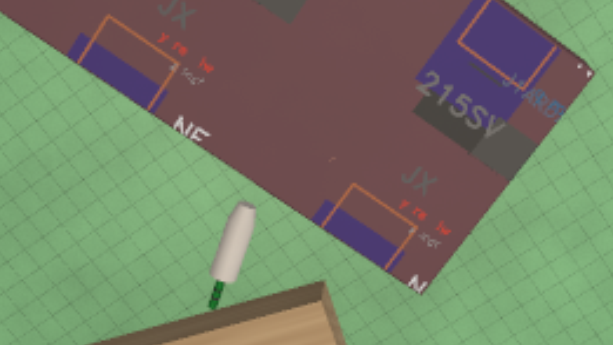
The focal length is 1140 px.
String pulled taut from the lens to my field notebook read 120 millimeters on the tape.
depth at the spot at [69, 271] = 444 millimeters
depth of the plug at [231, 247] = 425 millimeters
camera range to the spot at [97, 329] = 450 millimeters
